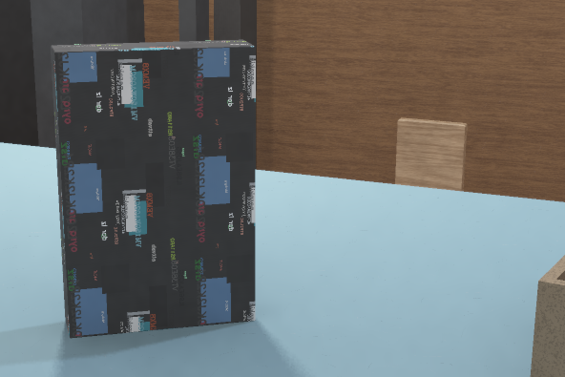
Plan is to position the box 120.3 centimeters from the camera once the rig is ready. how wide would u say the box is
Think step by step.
Depth ≈ 115.7 cm
Edge pixels: (59, 191), (255, 185)
Apparent span = sqrt((255 - 59)^2 + (191 - 185)^2) = 196 px
Focal length ≈ 1120 px
True span = depth * apparent span / focal length = 115.7 * 196 / 1120 = 20.2 cm
